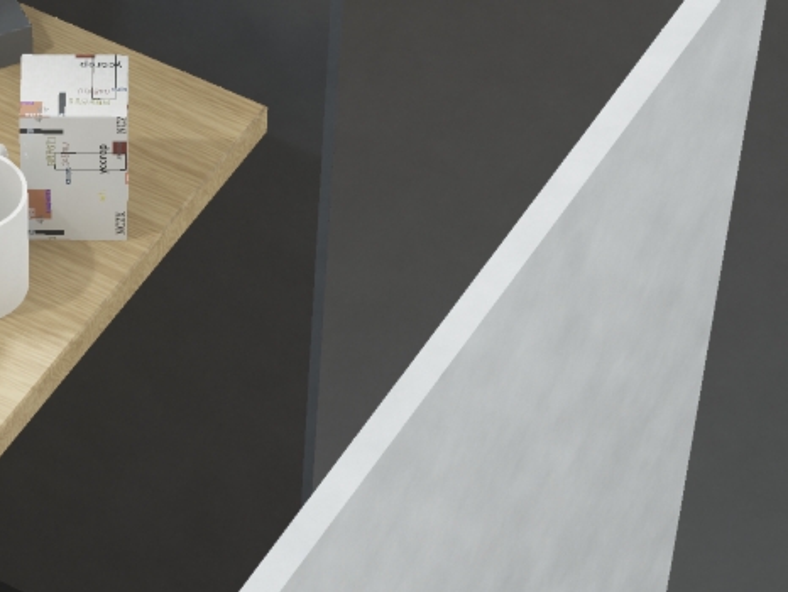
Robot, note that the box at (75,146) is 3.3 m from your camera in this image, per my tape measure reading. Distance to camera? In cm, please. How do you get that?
Distance = 330.0 cm (from the question)
There's nothing to calculate: the depth is 330.0 cm.
